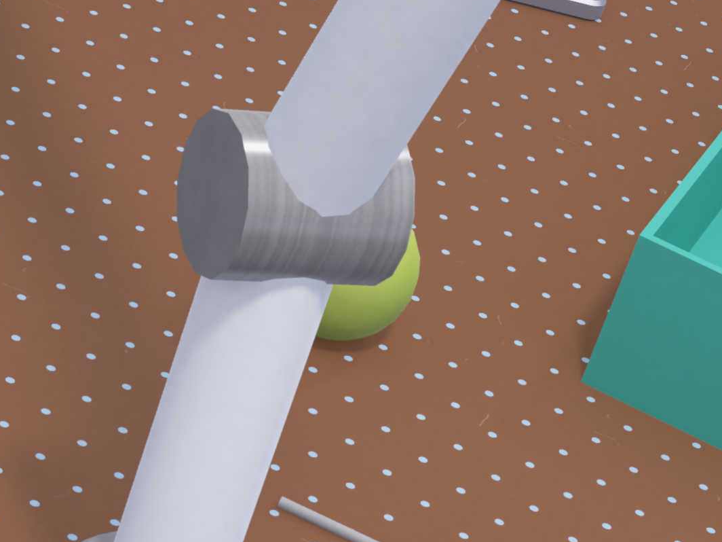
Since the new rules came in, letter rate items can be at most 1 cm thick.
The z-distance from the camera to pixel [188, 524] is 114 cm.
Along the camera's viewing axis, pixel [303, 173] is 106 cm out.
